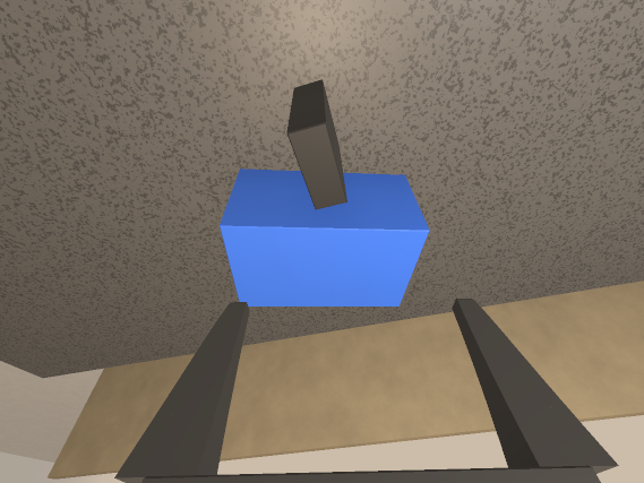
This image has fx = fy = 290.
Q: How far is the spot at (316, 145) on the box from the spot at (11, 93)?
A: Roughly 27.1 centimeters
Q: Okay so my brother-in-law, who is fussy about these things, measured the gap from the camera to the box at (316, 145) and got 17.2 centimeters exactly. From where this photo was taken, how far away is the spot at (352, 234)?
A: Roughly 22.4 centimeters
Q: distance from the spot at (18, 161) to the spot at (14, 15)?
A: Roughly 12.5 centimeters
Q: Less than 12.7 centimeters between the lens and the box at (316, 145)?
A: No
